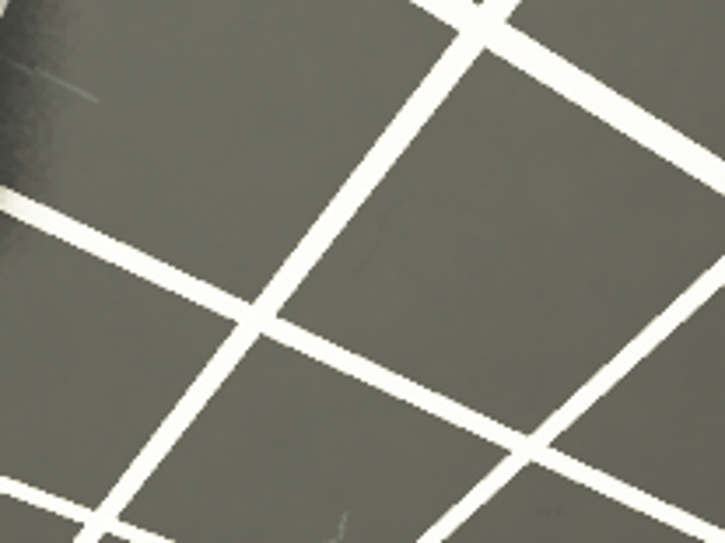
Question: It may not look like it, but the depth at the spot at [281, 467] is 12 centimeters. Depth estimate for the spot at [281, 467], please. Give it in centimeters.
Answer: 12 cm

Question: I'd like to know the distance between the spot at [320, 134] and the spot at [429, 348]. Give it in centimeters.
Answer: 2.7 cm

